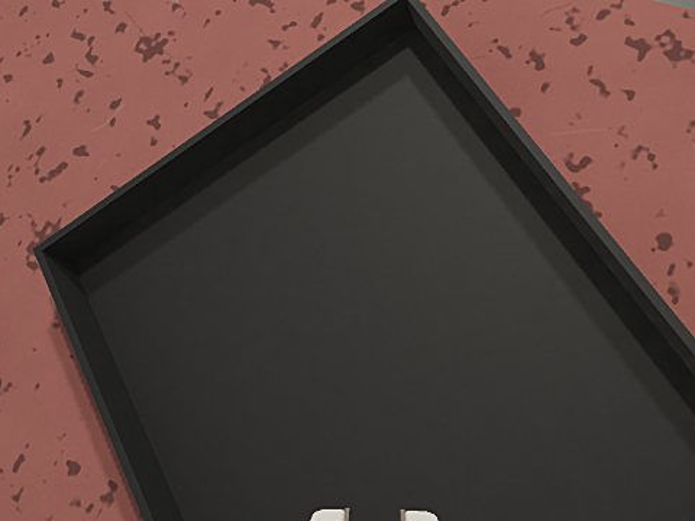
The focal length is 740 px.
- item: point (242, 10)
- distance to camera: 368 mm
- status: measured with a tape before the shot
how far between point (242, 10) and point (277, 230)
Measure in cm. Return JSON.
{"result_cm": 12.3}
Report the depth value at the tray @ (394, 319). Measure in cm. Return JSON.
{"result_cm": 29.2}
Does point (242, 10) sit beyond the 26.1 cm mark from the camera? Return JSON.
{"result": true}
